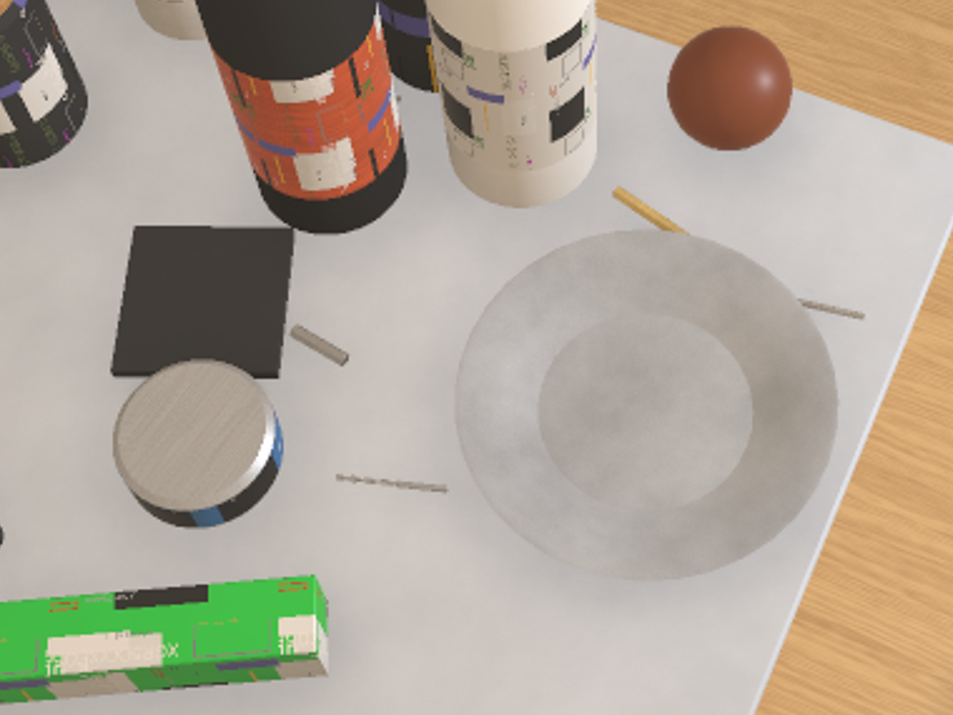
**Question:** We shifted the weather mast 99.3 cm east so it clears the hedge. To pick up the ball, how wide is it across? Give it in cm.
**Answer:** 6.9 cm

